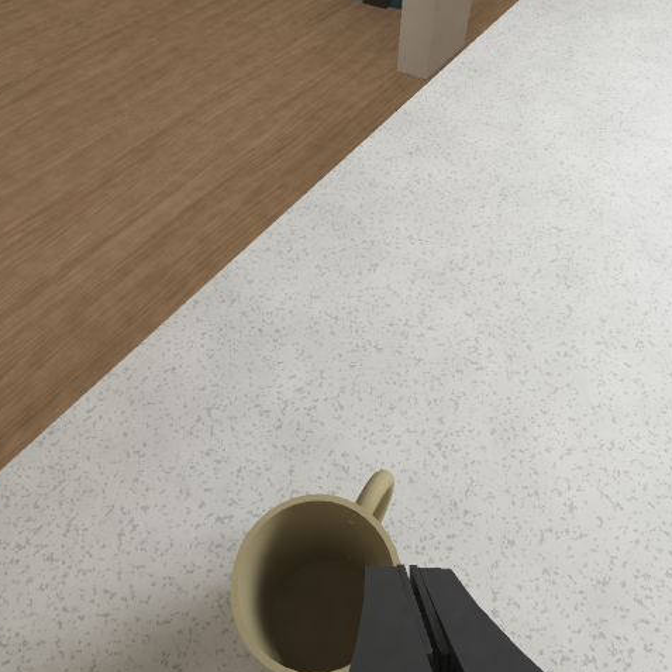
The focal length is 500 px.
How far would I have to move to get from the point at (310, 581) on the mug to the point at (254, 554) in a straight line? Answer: 9.7 cm
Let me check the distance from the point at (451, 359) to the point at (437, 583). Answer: 31.7 cm
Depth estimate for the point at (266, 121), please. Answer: 209.2 cm
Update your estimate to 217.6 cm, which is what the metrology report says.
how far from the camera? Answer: 217.6 cm
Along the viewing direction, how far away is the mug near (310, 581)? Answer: 31.5 cm
